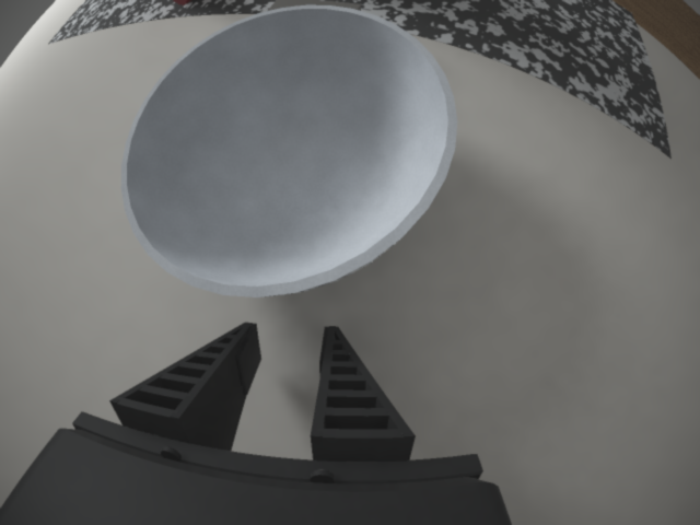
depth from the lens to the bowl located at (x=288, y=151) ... 5 inches
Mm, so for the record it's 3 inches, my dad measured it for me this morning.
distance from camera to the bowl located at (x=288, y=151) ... 3 inches
